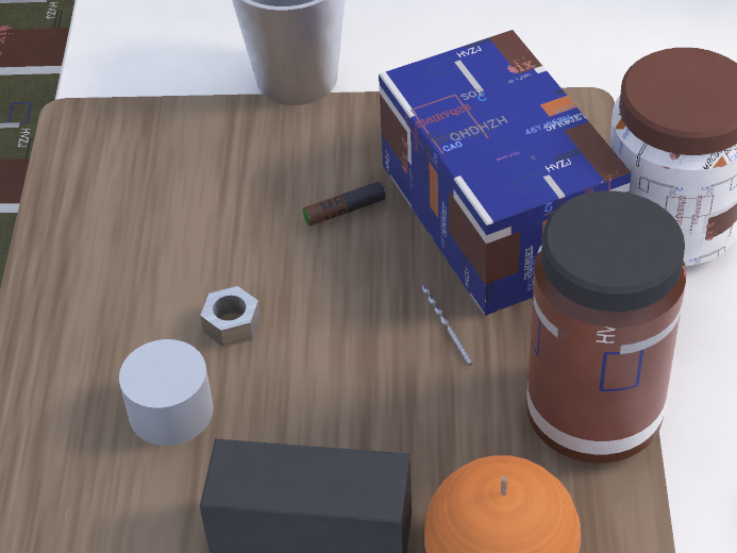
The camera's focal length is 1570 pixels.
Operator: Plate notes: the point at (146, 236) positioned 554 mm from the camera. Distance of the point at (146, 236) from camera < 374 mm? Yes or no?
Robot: no
